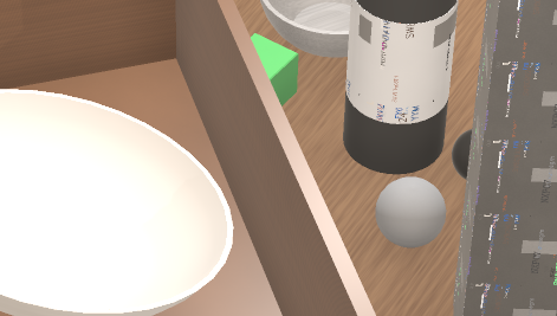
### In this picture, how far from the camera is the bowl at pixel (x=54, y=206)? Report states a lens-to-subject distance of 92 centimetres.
92 centimetres.

